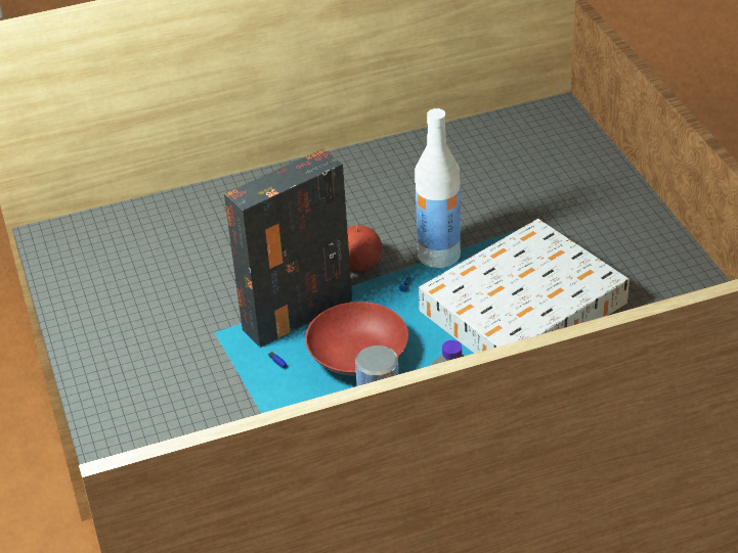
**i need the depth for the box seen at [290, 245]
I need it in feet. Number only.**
8

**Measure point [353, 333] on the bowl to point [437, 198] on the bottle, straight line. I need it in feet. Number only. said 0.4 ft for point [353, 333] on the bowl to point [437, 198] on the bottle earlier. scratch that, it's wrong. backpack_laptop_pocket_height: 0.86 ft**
0.9

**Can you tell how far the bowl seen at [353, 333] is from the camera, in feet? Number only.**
8.3

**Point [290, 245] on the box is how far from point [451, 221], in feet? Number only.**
1

